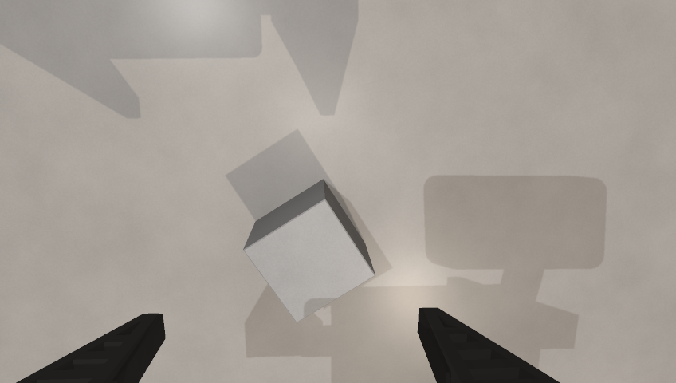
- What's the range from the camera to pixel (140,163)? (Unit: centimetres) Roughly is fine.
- approximately 23cm
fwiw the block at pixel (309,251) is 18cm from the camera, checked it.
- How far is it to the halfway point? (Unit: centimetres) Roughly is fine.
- 9cm
